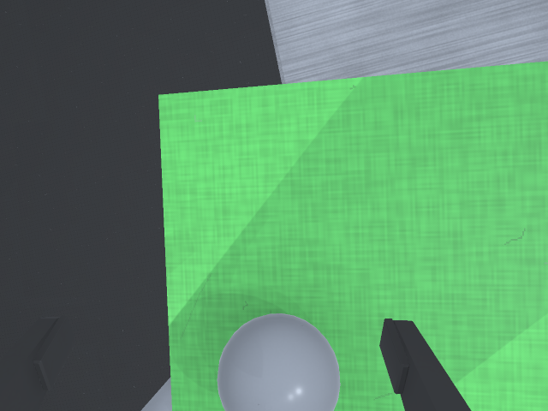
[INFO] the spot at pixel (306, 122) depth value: 0.21 meters.
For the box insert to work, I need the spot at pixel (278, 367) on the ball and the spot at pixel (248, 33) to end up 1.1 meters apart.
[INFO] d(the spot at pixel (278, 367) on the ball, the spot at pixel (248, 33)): 1.138 meters.
